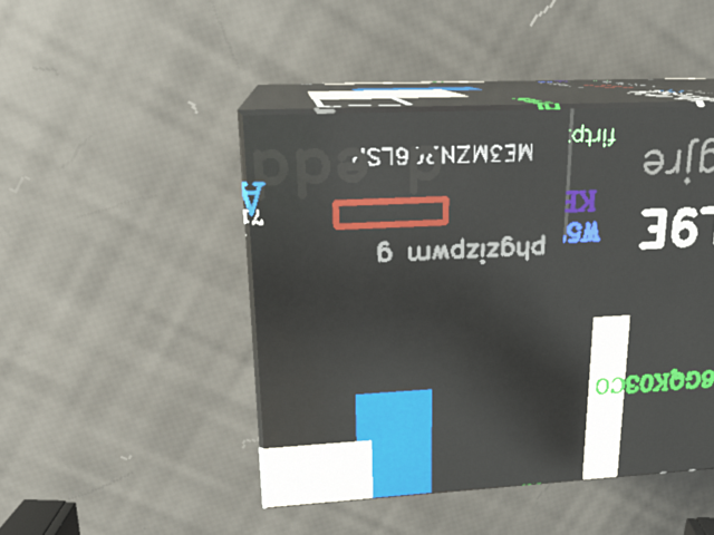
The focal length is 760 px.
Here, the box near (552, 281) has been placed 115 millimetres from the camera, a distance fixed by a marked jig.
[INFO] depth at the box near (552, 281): 115 millimetres
